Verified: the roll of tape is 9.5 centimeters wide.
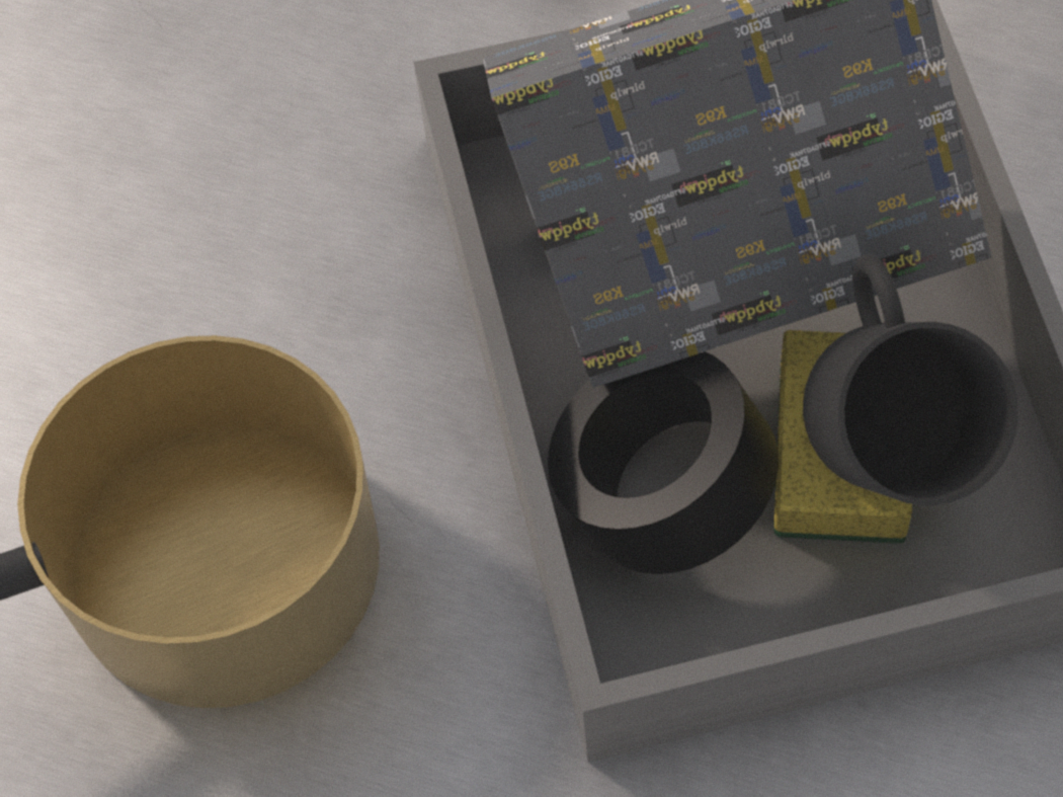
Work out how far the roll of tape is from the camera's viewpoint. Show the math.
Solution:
True span = 9.5 cm (as stated)
Opposite edges: (577, 521), (751, 400)
Span in the image = √((751 − 577)² + (521 − 400)²) = 212 px
Focal length ≈ 2220 px
Distance = focal length × true span / span in the image = 2220 × 9.5 / 212 = 99.5 cm
